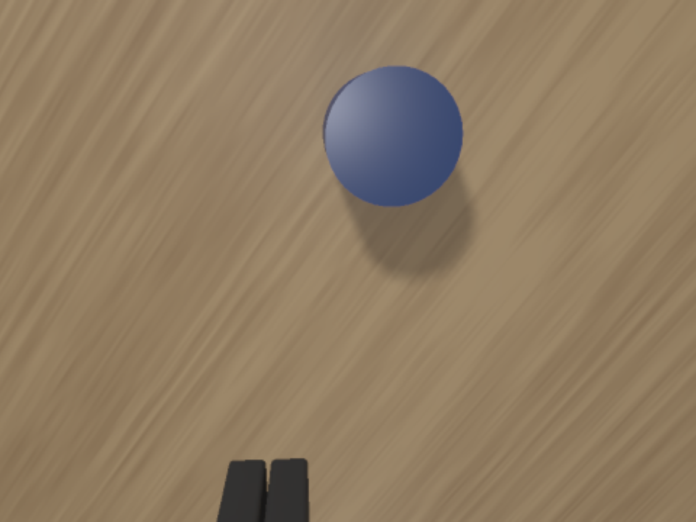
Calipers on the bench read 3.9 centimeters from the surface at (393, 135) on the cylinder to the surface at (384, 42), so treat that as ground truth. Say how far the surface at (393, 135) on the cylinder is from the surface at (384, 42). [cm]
3.9 centimeters
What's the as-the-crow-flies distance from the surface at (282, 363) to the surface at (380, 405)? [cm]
4.1 centimeters
